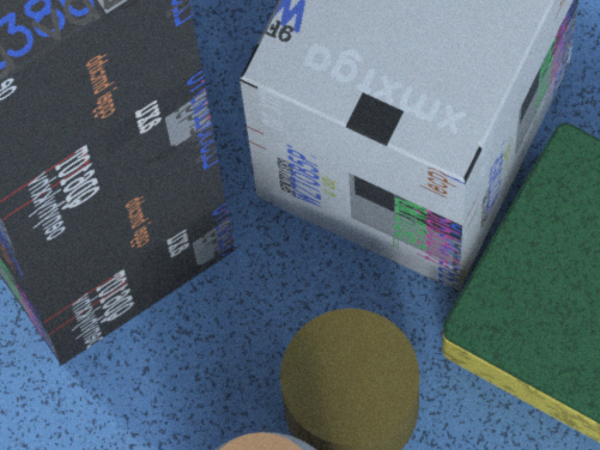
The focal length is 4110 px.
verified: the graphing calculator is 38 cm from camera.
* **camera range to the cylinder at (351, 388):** 112 cm
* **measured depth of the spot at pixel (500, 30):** 105.3 cm
